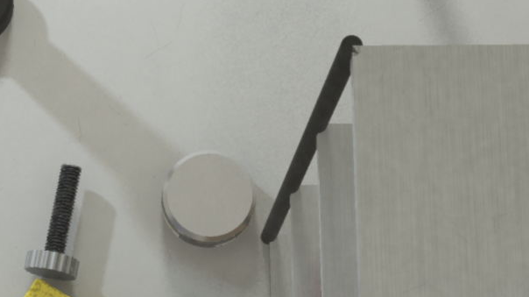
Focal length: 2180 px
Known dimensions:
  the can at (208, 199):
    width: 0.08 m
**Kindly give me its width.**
0.08 m

